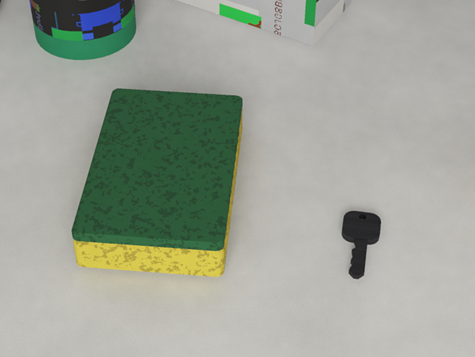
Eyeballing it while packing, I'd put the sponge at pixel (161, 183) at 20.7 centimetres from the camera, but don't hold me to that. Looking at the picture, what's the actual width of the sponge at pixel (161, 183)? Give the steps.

Depth ≈ 48.9 cm
Opposite edges: (87, 175), (234, 186)
Size in pixels = √((234 − 87)² + (186 − 175)²) = 147 px
Focal length ≈ 960 px
Actual size = depth × size in pixels / focal length = 48.9 × 147 / 960 = 7.5 cm
